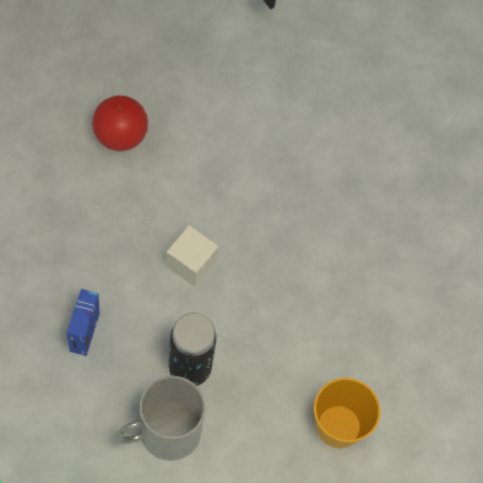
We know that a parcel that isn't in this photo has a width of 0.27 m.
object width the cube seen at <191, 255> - 0.06 m
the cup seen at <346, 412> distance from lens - 1.87 m
